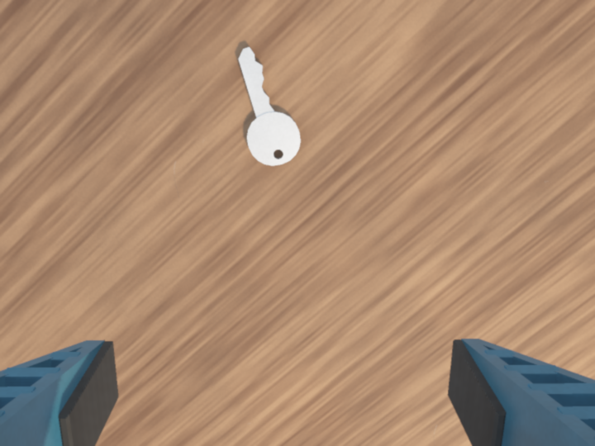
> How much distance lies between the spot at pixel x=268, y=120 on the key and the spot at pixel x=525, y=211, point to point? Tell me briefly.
Somewhere around 113 millimeters.
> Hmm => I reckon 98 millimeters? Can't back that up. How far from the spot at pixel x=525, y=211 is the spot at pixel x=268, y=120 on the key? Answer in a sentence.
They're about 113 millimeters apart.
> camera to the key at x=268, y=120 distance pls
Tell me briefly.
215 millimeters from the camera.
